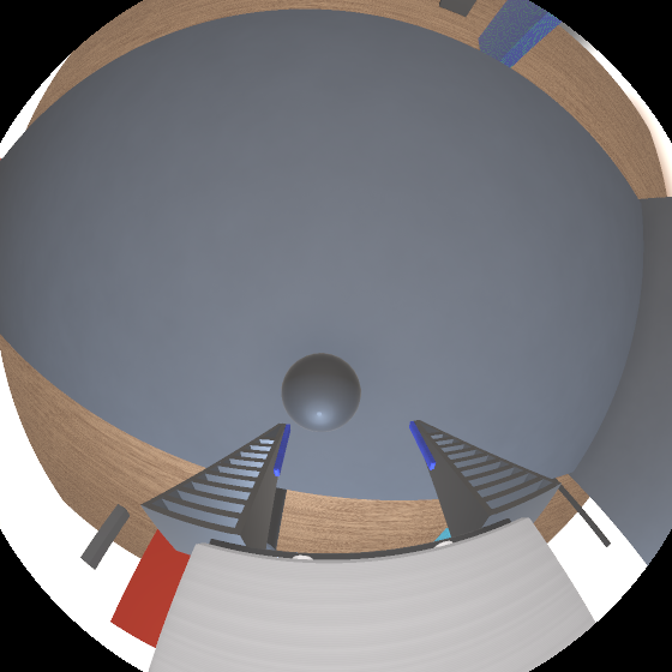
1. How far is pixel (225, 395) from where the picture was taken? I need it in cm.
20
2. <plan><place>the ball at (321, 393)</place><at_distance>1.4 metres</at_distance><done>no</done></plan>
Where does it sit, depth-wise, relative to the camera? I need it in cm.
14.1
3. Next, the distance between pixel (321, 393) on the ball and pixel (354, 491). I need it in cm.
17.1
